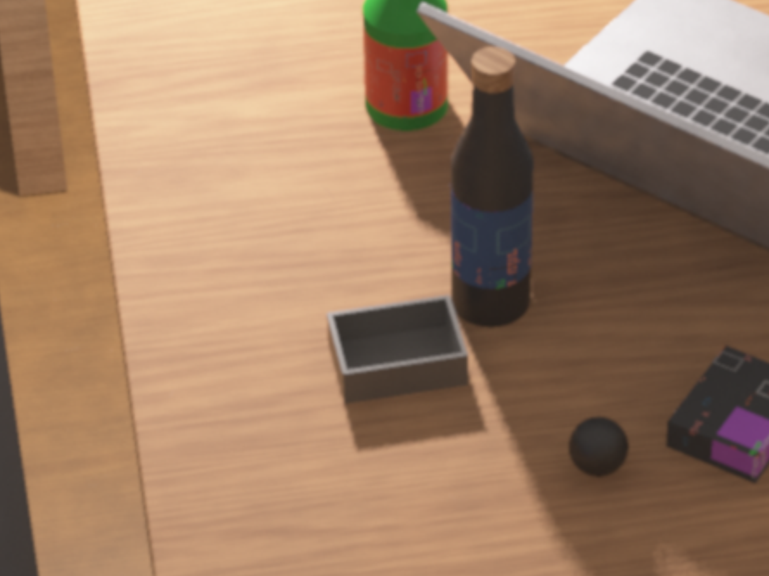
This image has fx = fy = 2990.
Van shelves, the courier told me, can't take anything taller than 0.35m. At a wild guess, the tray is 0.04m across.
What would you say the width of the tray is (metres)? 0.1
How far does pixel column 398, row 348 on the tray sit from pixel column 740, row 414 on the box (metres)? 0.26
